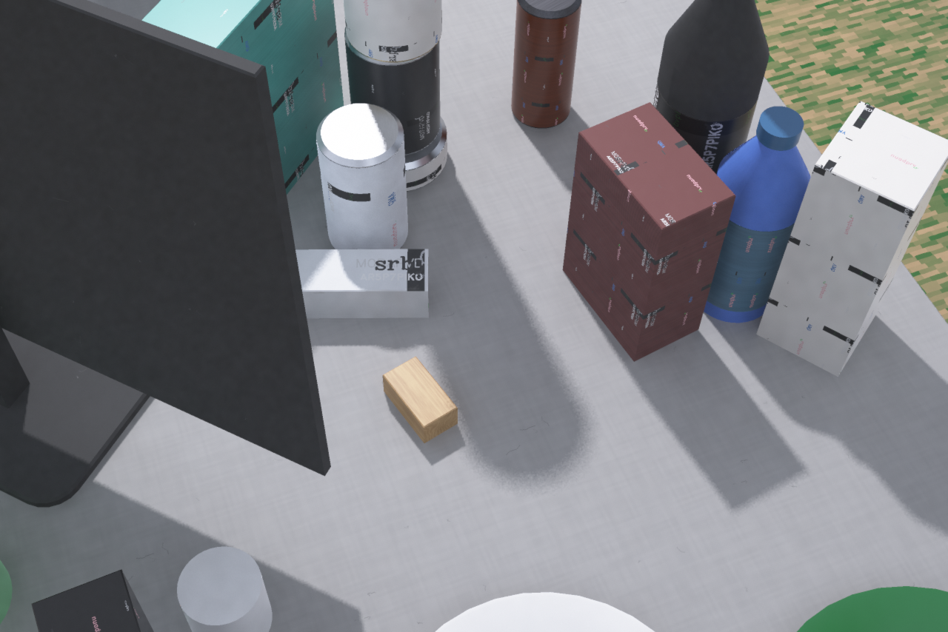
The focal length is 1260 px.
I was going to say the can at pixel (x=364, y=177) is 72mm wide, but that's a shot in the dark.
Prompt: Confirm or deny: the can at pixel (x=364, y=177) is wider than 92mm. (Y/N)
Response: N

